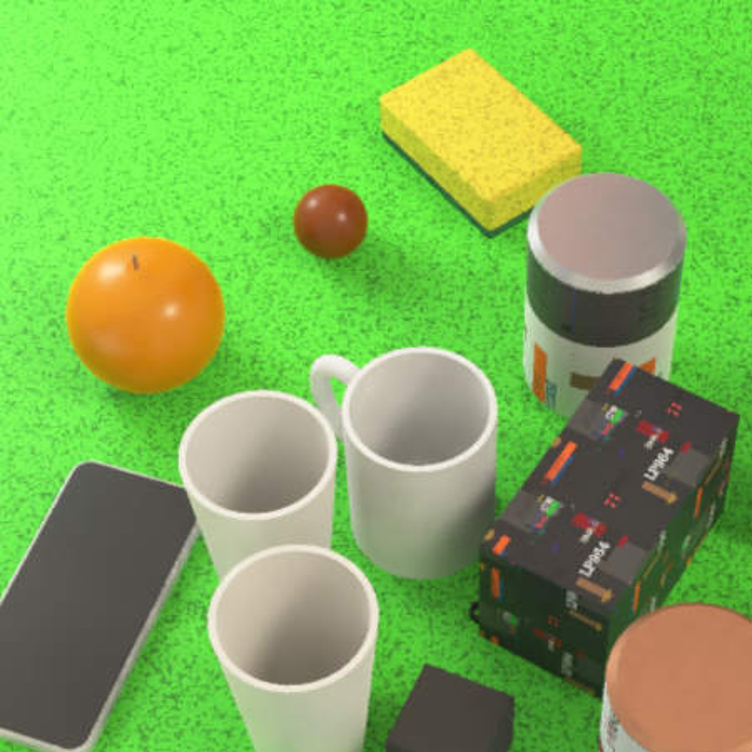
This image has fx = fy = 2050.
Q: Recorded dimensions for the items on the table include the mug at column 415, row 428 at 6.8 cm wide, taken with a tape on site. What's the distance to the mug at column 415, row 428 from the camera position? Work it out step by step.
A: Real size ≈ 6.8 cm (from the question)
Opposite edges: (345, 469), (495, 457)
Size in the image = √((495 − 345)² + (469 − 457)²) = 150 px
Depth = focal length × real size / size in the image = 2050 × 6.8 / 150 = 92.9 cm
